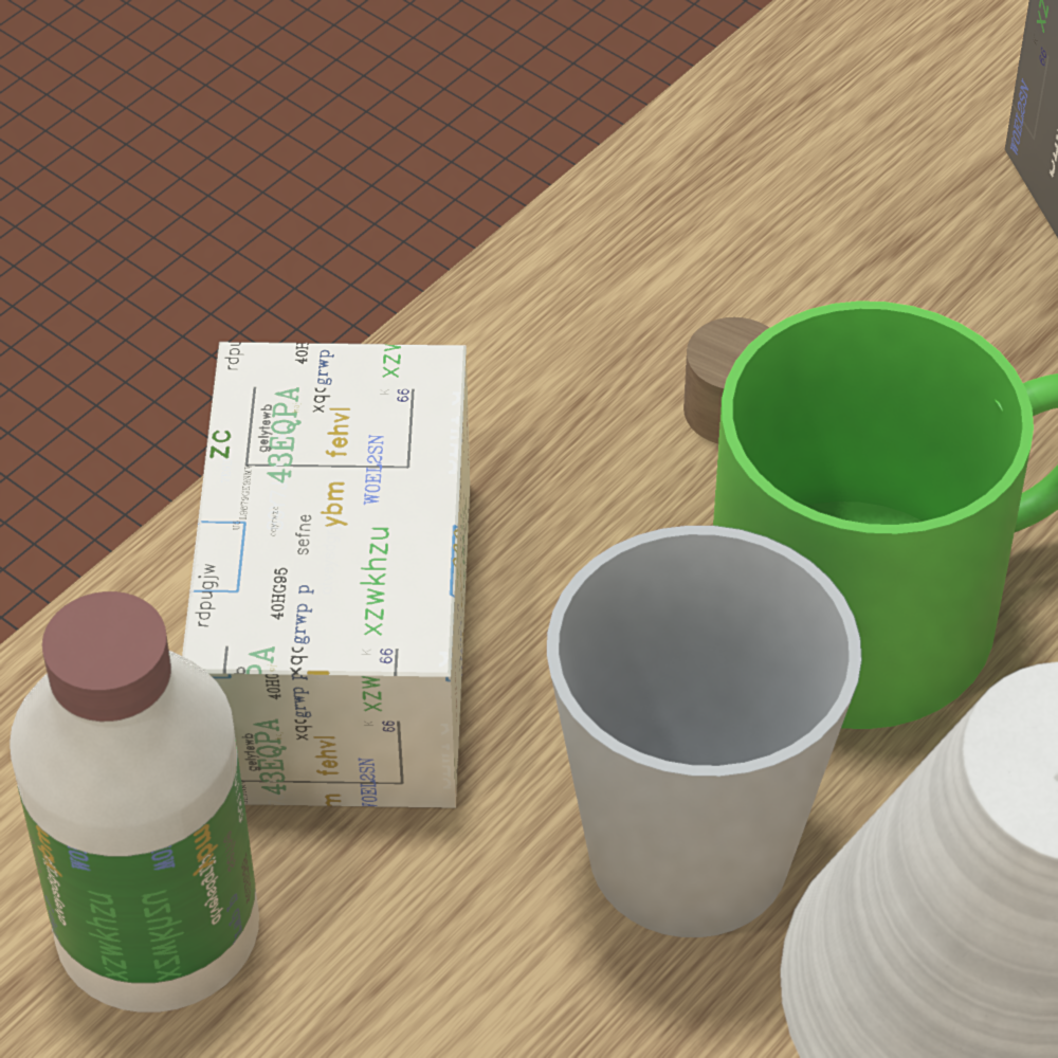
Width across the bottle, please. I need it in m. 0.055
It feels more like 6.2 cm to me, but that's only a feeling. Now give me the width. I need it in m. 0.055
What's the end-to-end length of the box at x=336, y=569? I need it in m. 0.135
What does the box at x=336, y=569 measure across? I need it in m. 0.078
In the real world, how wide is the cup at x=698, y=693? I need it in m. 0.075
